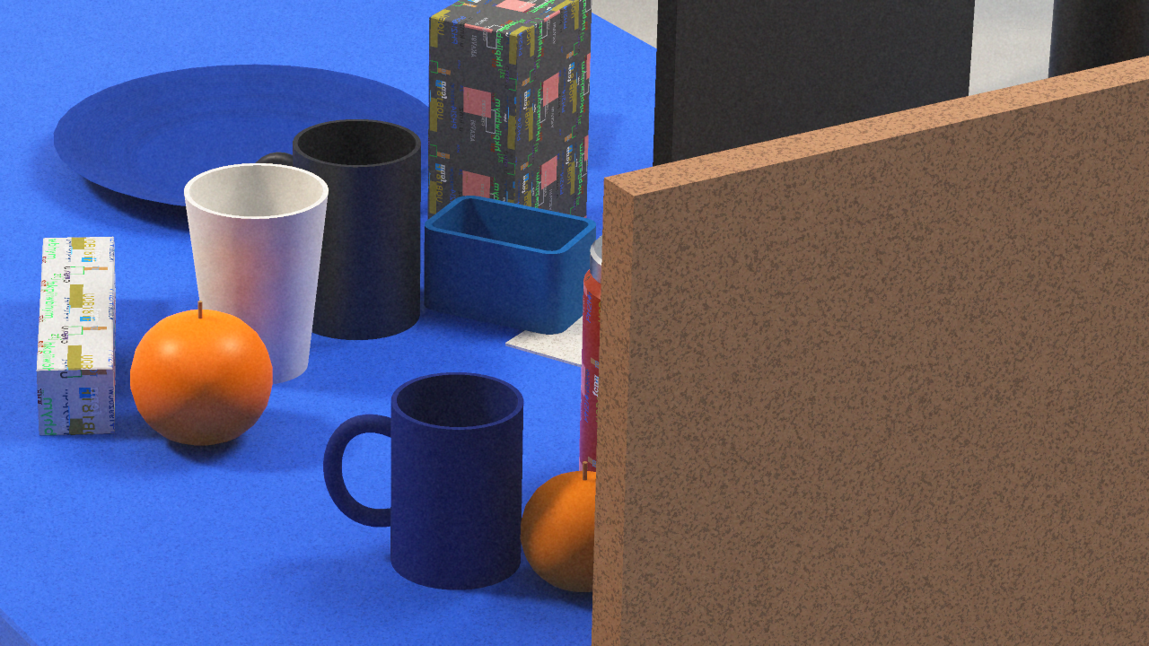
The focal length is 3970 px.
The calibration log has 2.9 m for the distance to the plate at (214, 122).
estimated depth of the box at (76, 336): 2.46 m.
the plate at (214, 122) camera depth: 2.9 m.
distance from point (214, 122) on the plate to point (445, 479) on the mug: 0.73 m.
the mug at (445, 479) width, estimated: 0.12 m.
